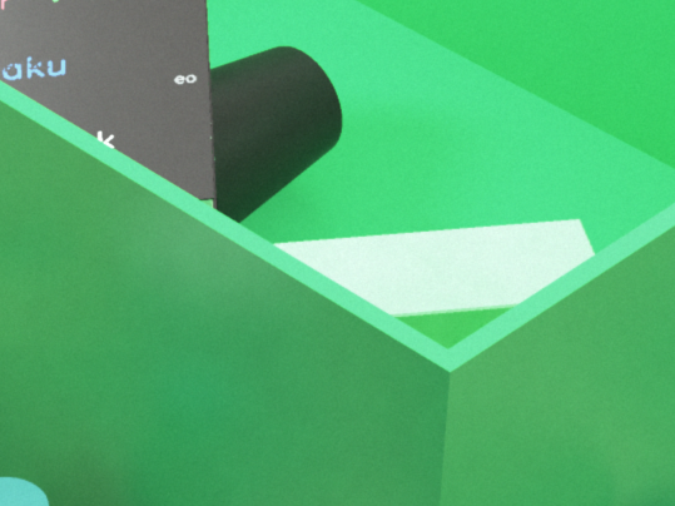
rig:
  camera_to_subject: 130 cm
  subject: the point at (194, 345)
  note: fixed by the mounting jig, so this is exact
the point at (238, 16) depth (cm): 194
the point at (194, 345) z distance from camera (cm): 130
